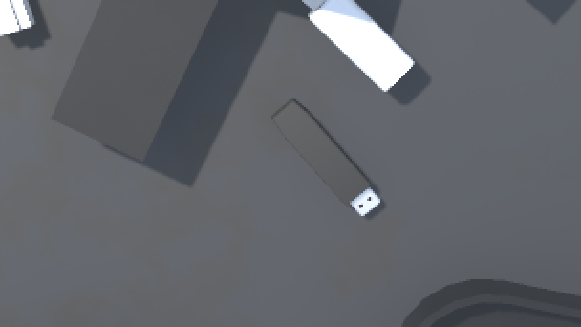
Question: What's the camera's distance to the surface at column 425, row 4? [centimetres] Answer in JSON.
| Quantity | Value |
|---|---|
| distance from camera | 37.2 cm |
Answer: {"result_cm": 37.2}

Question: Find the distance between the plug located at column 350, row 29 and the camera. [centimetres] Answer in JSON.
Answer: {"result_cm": 36}

